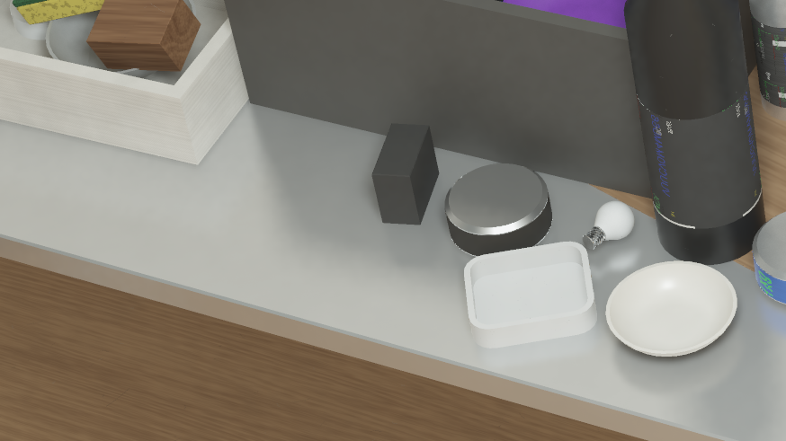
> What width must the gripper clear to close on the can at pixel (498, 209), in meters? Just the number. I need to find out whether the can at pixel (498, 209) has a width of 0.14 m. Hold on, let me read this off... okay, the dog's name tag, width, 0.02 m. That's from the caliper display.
0.08
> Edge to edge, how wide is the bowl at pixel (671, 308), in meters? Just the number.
0.1
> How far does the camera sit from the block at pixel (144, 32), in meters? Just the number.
2.86
